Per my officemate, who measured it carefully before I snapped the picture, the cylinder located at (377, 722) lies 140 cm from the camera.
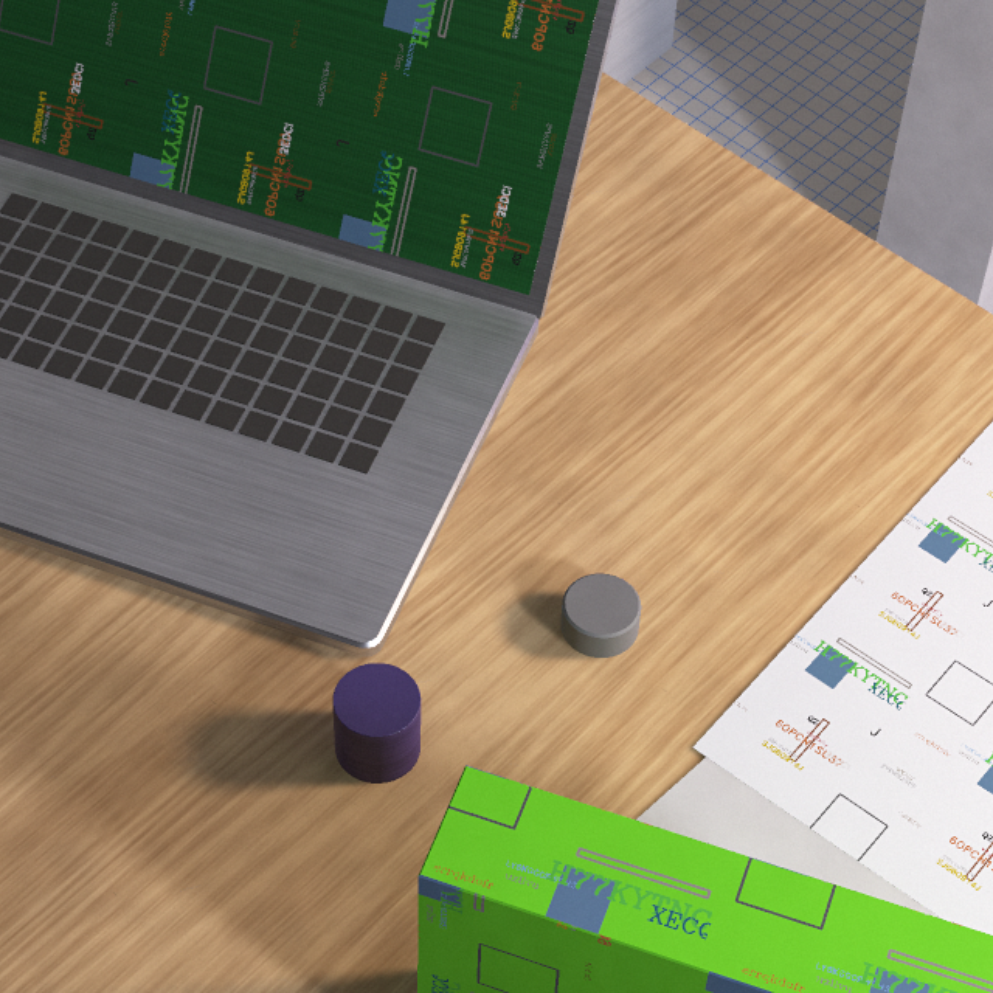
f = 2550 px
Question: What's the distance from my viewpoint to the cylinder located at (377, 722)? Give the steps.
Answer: Distance from the camera ≈ 140.0 cm, as given
No estimate is needed, so the answer is 140.0 cm.
